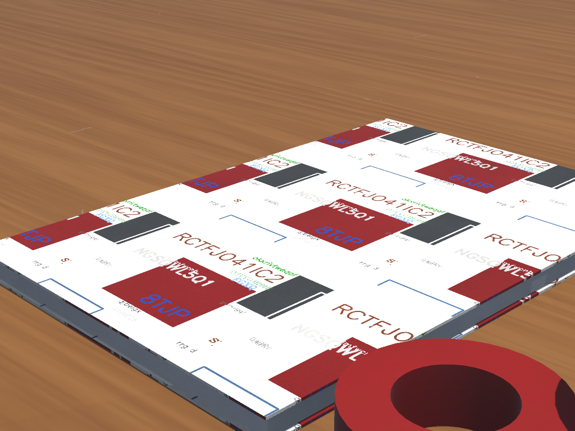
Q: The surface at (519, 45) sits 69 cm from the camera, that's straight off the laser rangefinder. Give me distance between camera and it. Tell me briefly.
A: 69 cm from the camera.
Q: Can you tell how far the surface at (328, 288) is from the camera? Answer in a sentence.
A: That's 33.2 cm.
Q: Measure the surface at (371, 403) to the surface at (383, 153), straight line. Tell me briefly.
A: 21.8 cm
